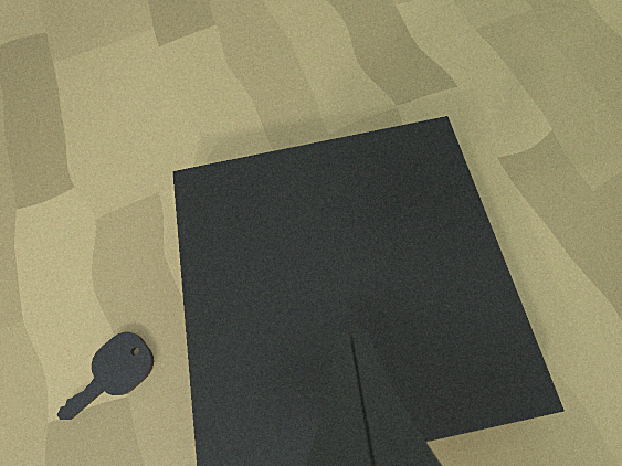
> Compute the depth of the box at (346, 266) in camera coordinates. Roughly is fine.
roughly 19 centimetres
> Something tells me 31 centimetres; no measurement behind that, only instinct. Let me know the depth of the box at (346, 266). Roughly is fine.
roughly 19 centimetres
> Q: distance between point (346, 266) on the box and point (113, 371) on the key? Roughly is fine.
roughly 12 centimetres
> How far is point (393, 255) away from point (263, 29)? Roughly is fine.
roughly 18 centimetres
